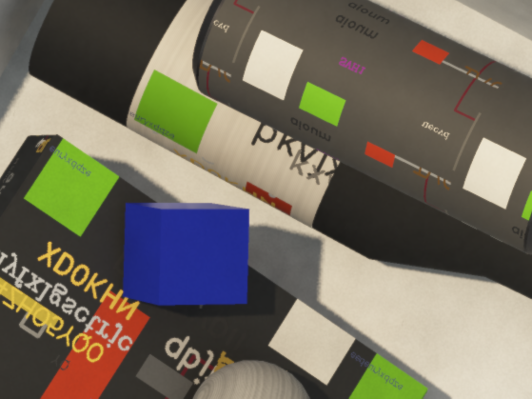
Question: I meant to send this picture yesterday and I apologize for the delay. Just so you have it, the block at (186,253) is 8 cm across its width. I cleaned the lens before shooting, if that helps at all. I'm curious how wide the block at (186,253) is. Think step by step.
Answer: True span ≈ 8.0 cm (given)
There's nothing to calculate: the width is 8.0 cm.
